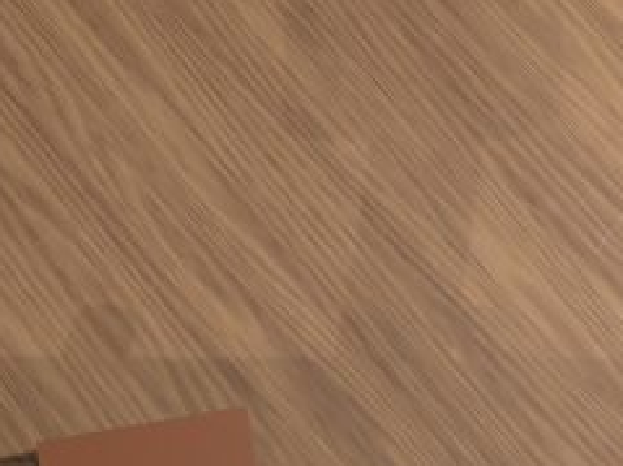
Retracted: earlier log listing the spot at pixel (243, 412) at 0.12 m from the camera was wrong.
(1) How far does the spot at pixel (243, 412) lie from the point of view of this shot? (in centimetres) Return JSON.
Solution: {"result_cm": 35.4}
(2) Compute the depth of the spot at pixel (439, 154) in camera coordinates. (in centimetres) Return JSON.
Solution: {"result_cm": 41.2}
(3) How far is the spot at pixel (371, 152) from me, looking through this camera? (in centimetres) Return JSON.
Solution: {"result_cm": 40.9}
